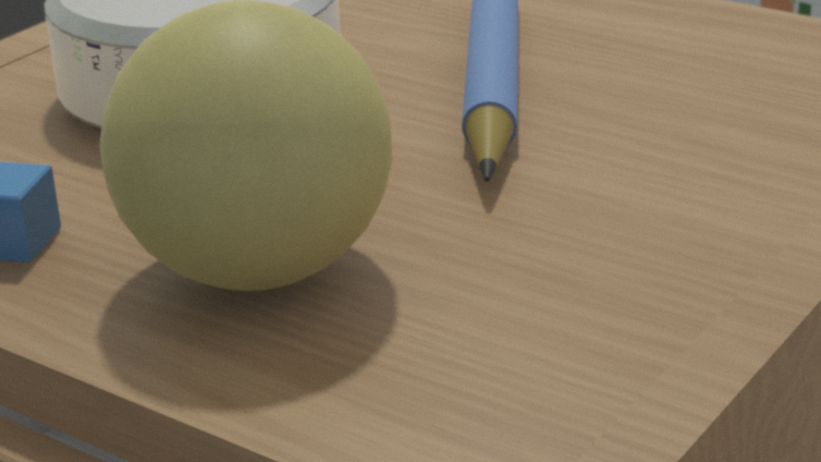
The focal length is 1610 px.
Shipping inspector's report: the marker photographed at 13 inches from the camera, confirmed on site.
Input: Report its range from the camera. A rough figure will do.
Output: 13 inches.
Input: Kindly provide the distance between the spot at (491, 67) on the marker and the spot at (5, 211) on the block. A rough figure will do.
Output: 4 inches.
